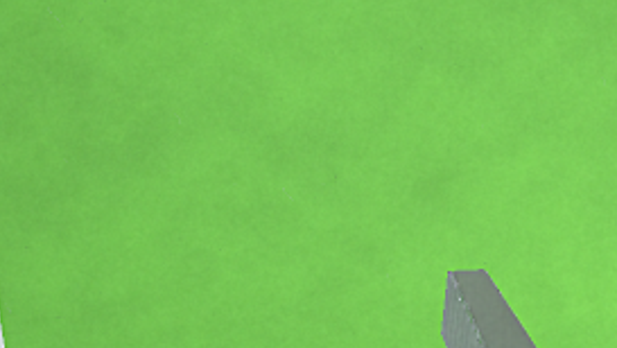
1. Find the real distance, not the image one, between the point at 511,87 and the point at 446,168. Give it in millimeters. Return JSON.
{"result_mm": 53}
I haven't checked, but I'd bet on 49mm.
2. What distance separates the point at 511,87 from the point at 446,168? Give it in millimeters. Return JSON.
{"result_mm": 53}
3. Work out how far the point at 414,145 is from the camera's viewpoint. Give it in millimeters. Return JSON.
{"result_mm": 452}
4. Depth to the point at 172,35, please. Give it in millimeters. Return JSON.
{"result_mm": 411}
